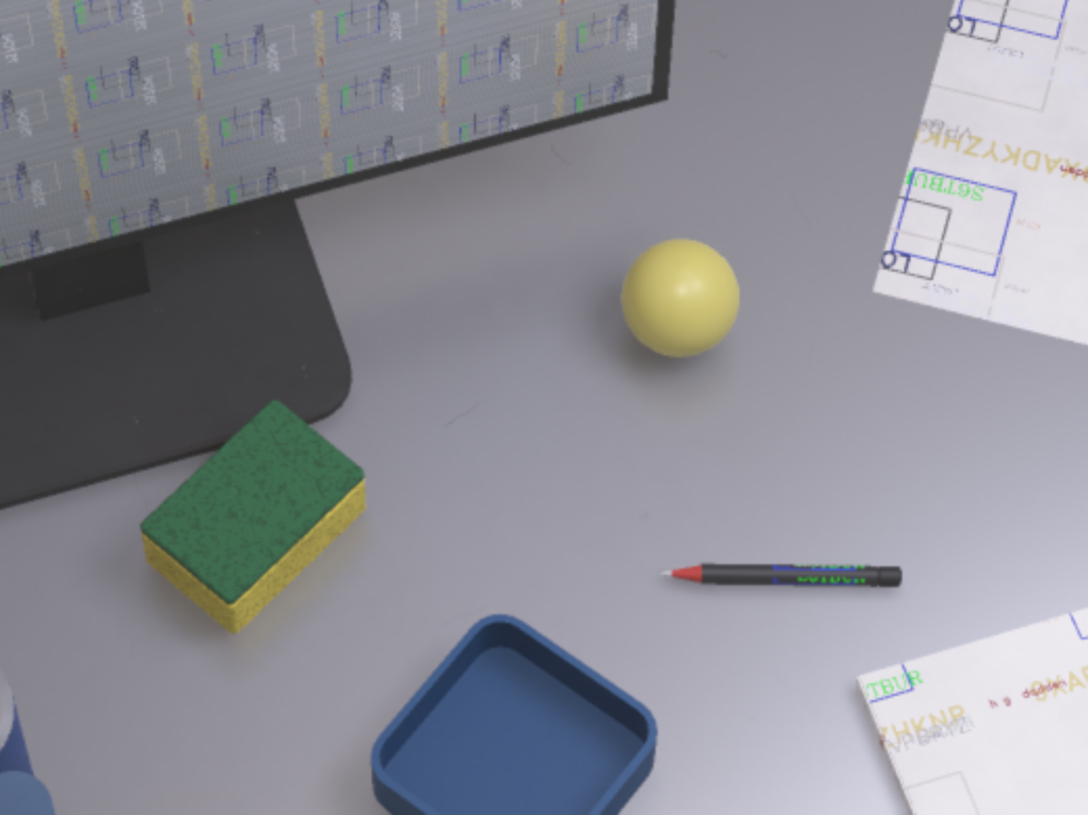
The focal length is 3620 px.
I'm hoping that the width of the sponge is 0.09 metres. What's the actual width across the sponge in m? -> 0.07
